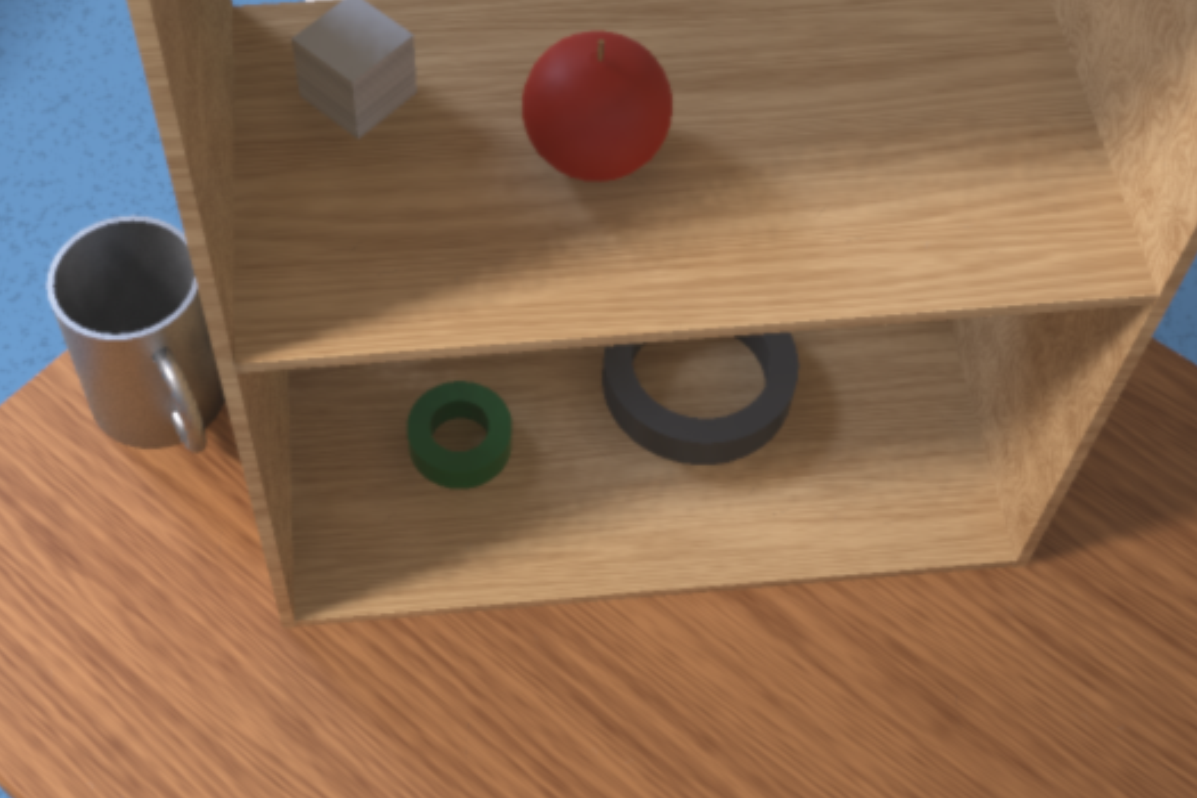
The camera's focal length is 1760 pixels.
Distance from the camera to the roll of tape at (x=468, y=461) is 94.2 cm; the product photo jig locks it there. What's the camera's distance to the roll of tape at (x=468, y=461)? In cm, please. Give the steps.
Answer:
Distance = 94.2 cm (as stated)
So the depth is 94.2 cm.
